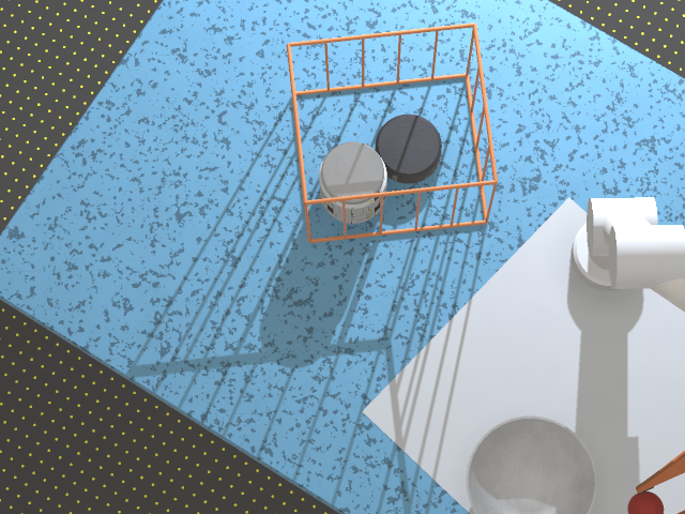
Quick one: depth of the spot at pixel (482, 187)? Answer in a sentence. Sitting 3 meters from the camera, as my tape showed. The camera is 3 meters from the spot at pixel (482, 187).
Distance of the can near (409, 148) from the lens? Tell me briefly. 2.98 meters.
